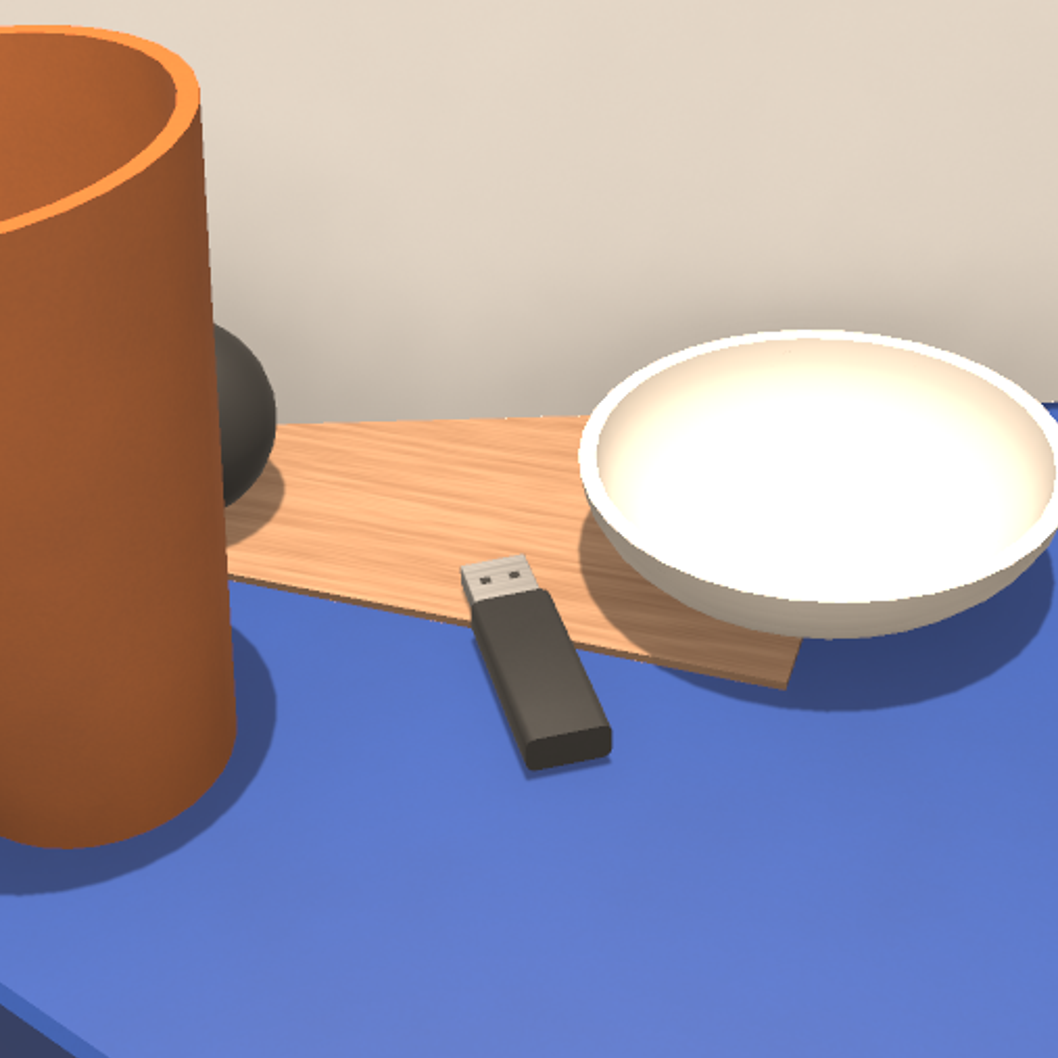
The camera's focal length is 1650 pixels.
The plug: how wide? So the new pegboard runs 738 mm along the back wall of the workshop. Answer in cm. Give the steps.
Distance from the camera ≈ 27.6 cm
Edges: (490, 678), (572, 645)
Size in pixels = √((572 − 490)² + (678 − 645)²) = 88 px
Physical size = distance from the camera × size in pixels ÷ focal length = 27.6 × 88 ÷ 1650 = 1.5 cm
